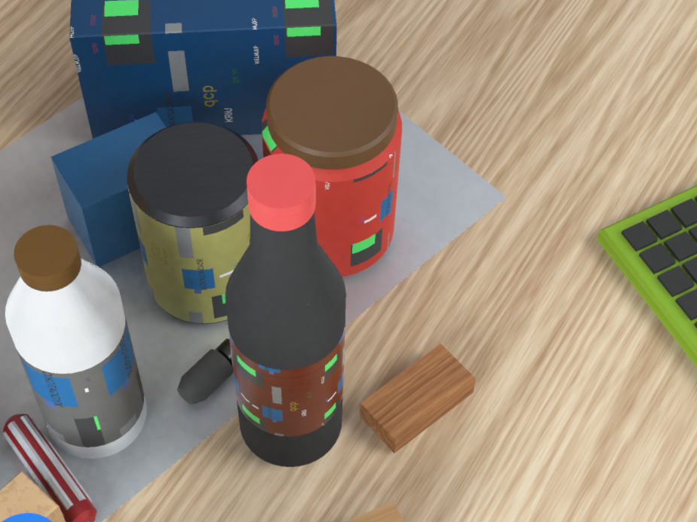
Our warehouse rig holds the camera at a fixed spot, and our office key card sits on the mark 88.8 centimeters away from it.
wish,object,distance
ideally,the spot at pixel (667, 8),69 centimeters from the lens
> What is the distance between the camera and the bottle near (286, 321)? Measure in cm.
approx. 62.3 centimeters
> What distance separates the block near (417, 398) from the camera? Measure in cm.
approx. 75.5 centimeters
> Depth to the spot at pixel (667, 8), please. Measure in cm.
approx. 95.4 centimeters
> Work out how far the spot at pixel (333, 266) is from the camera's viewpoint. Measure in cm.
approx. 64 centimeters
